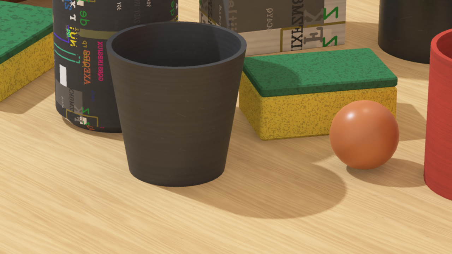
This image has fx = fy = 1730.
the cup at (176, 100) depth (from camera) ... 93.9 centimetres
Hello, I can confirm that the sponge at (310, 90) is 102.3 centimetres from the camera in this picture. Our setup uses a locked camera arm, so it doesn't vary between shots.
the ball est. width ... 3.9 centimetres
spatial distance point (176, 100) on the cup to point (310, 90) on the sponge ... 11.4 centimetres
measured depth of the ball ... 96.9 centimetres
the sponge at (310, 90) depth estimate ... 102.3 centimetres
